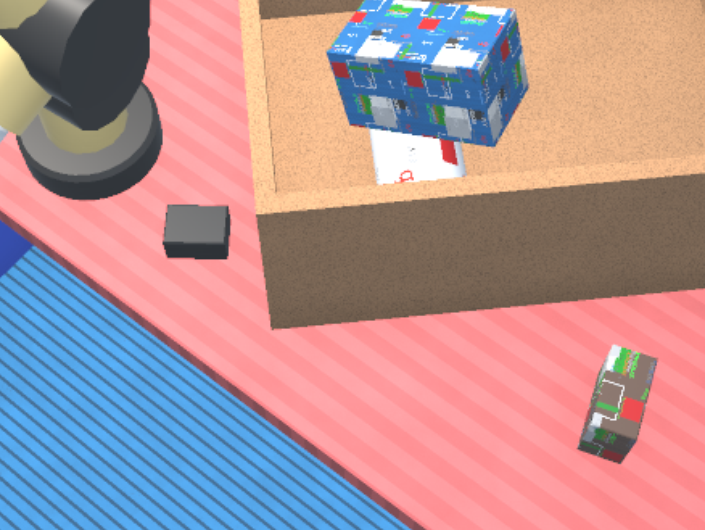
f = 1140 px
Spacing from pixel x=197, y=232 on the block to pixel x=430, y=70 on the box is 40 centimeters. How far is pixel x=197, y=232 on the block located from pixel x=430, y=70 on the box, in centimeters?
40 centimeters
